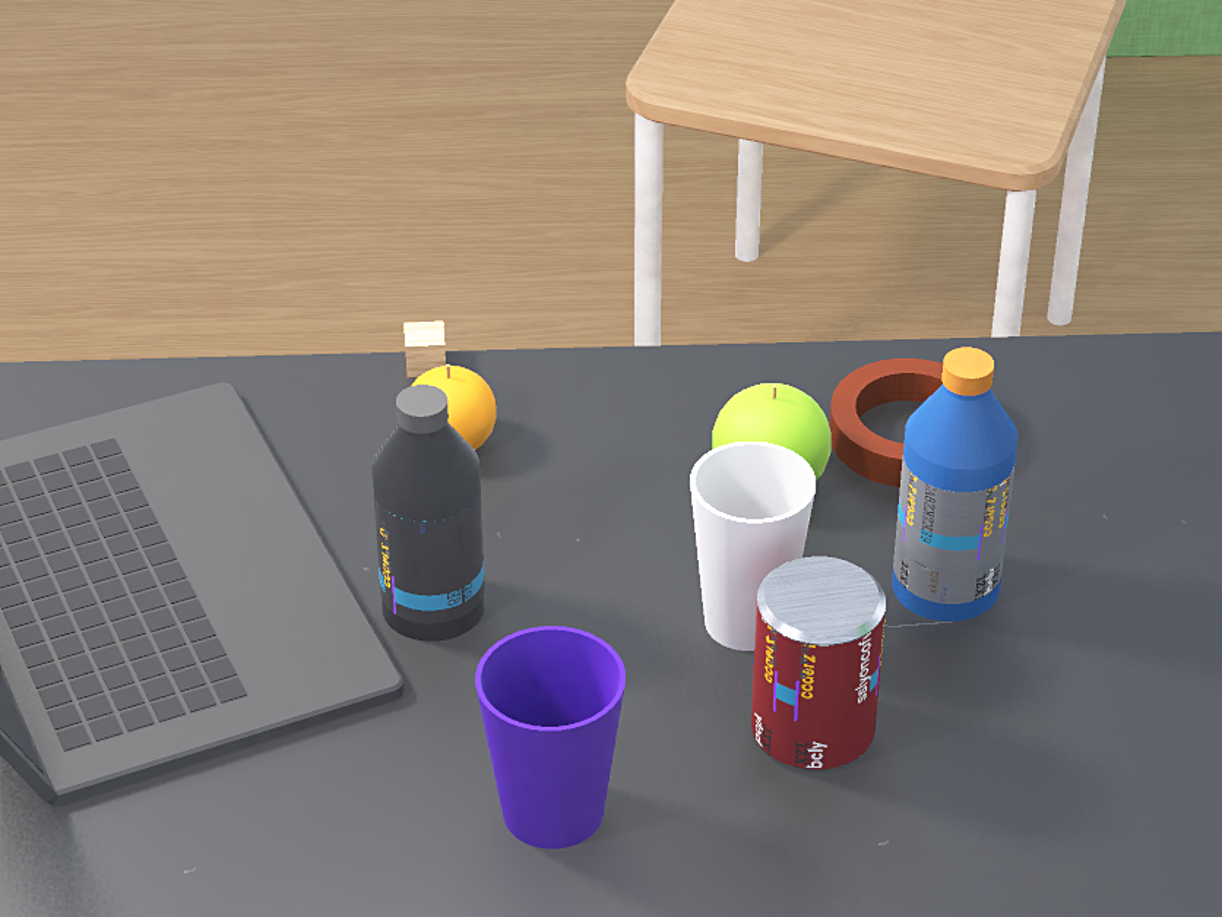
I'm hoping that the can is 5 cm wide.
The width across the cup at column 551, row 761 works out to 7 cm.
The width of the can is 7 cm.
